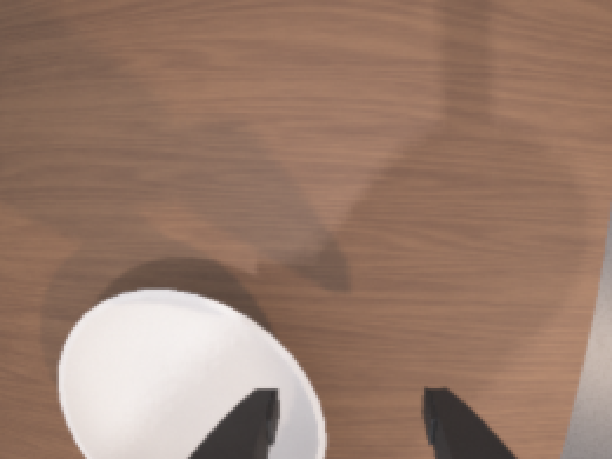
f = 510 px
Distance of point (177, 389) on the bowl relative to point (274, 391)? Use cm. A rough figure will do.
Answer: 8 cm
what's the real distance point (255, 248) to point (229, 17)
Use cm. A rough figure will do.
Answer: 9 cm
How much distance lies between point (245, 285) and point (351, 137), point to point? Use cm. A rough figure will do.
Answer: 8 cm
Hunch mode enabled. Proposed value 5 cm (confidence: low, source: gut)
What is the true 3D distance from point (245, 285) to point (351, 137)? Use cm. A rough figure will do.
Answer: 8 cm
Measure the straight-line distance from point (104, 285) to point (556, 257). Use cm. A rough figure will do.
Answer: 20 cm
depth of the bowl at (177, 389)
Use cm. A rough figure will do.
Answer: 23 cm
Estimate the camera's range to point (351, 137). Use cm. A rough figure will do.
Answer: 19 cm
